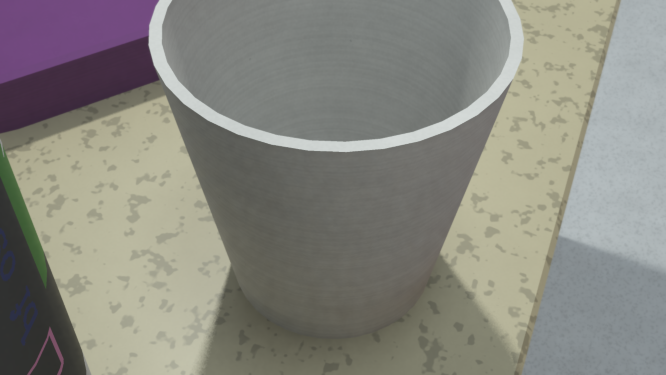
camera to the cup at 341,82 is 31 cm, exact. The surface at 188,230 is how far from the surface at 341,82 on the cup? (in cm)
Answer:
8.4
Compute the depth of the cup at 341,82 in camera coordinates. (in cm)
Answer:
31
